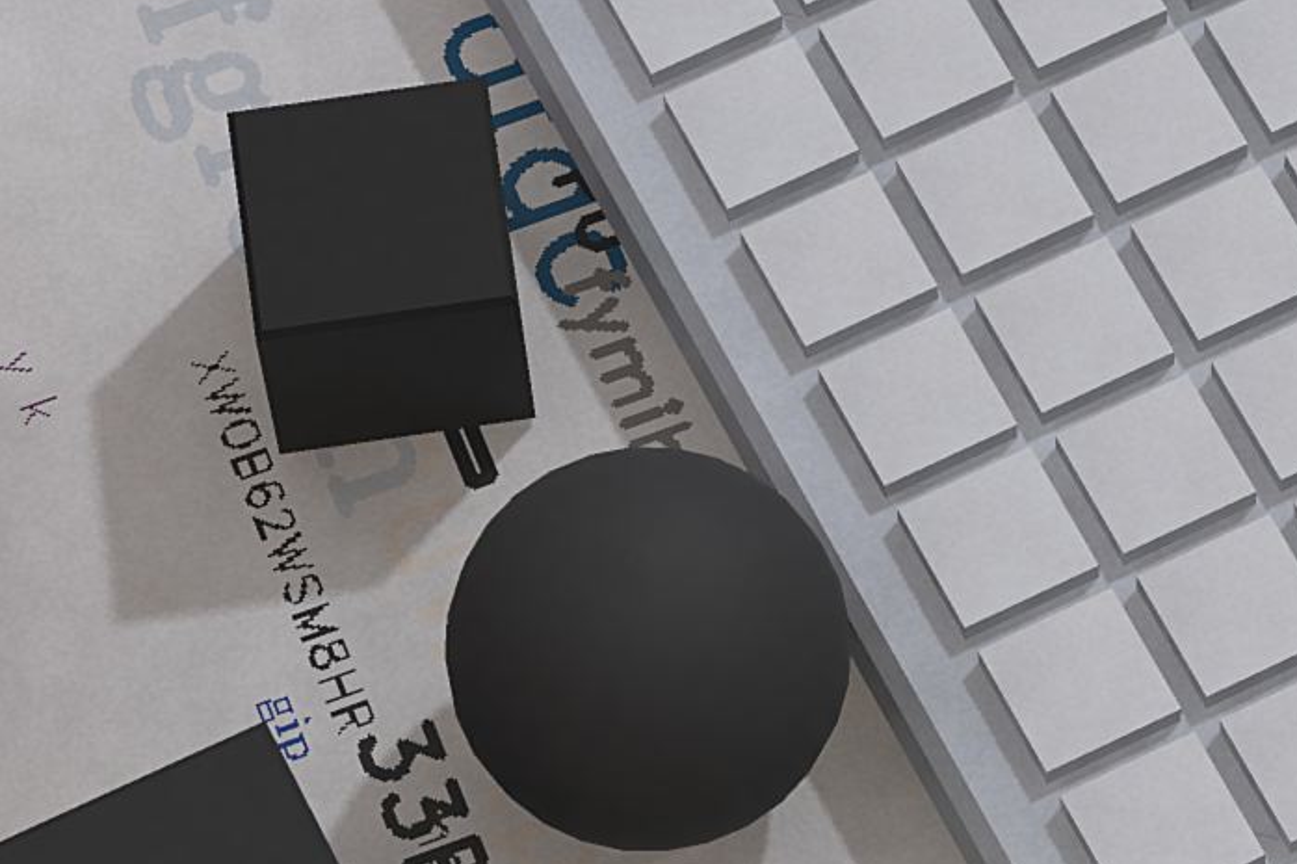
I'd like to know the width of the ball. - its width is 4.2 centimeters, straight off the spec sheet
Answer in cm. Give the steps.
True size ≈ 4.2 cm (as stated)
There's nothing to calculate: the width is 4.2 cm.
